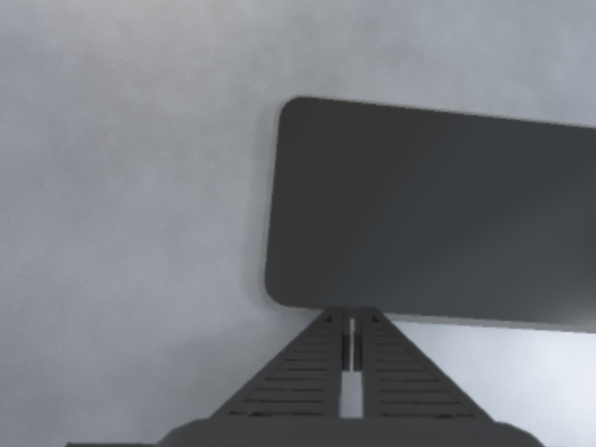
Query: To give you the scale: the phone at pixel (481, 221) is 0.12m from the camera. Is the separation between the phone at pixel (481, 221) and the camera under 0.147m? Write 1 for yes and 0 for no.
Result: 1
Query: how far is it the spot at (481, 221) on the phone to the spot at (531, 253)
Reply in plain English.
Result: 0.015m
